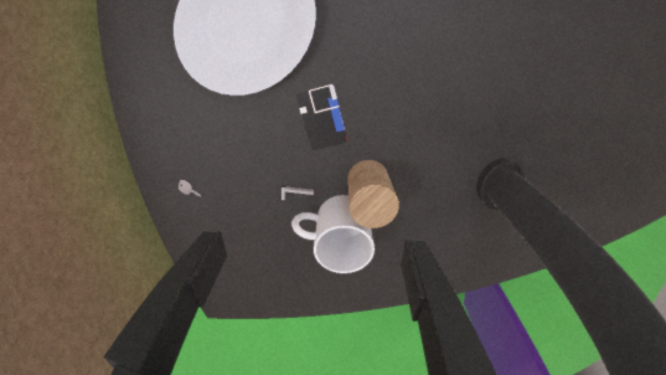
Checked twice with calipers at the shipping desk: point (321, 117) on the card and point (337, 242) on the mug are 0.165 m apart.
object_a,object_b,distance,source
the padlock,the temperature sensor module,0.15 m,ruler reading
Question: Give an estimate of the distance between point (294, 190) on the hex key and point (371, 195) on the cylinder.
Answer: It comes to 0.113 m.

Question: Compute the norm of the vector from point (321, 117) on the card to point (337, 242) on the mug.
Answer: Straight line: 0.165 m.

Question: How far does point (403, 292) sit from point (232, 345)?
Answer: I get 1.631 m.

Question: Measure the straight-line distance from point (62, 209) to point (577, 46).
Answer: It comes to 0.794 m.

